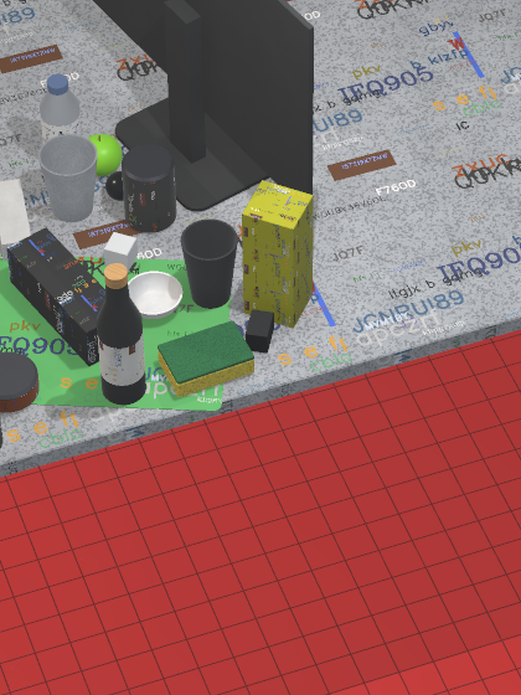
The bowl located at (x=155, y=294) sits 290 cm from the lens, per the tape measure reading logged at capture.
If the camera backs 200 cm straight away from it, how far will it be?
490 cm
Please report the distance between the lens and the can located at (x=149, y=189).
291 cm
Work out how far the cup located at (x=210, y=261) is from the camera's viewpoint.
282 cm
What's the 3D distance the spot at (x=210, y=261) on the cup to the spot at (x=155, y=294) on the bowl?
10 cm
